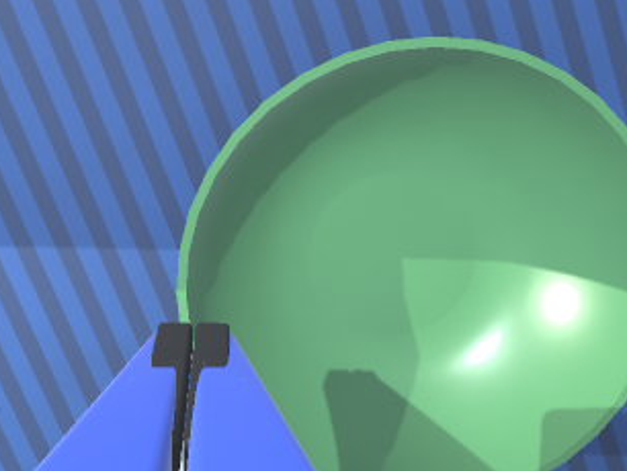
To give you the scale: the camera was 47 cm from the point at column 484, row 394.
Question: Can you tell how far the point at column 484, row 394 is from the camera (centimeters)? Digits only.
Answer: 47

